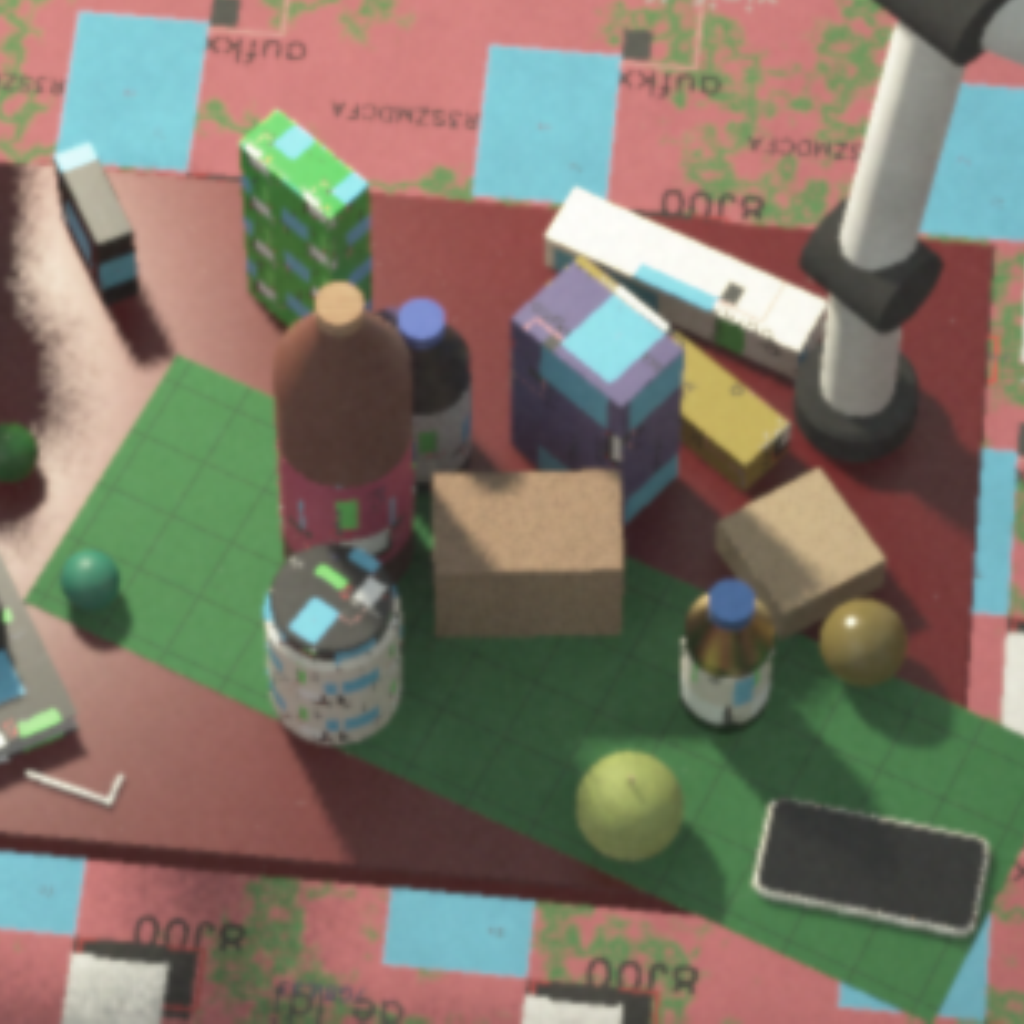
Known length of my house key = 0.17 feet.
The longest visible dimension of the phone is 0.5 feet.
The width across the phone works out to 0.2 feet.
